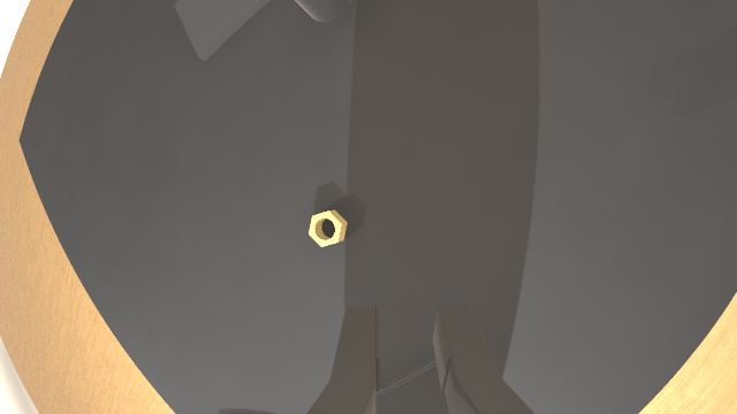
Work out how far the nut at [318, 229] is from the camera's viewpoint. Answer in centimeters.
The camera is separated from the nut at [318, 229] by 21.4 centimeters.
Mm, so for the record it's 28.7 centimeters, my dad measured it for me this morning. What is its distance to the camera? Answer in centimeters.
The distance between the lens and the nut at [318, 229] is 28.7 centimeters.
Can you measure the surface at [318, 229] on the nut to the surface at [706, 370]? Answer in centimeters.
A straight line from the surface at [318, 229] on the nut to the surface at [706, 370] would be 206.5 centimeters long.
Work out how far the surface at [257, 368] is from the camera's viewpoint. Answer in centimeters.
The camera is separated from the surface at [257, 368] by 32 centimeters.
